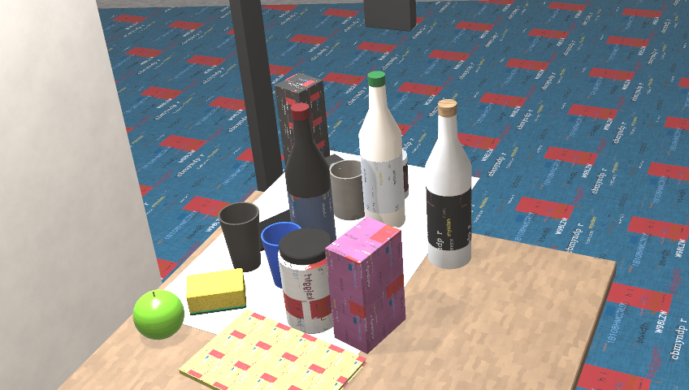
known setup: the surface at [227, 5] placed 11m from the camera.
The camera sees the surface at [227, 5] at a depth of 11m.
